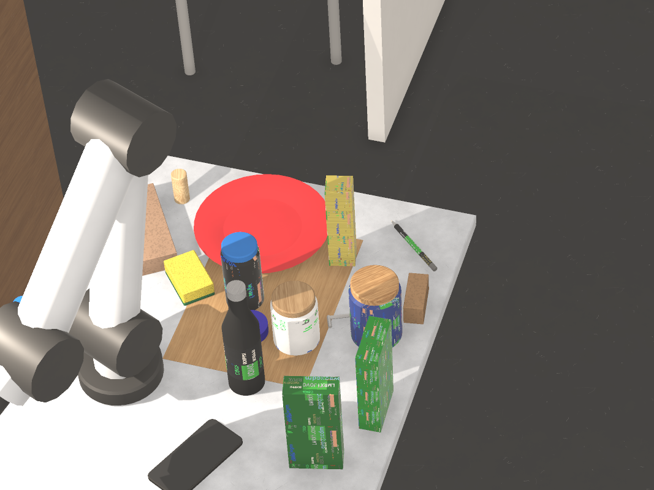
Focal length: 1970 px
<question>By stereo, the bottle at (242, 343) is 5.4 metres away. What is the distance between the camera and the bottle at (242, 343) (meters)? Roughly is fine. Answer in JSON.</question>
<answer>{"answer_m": 5.4}</answer>
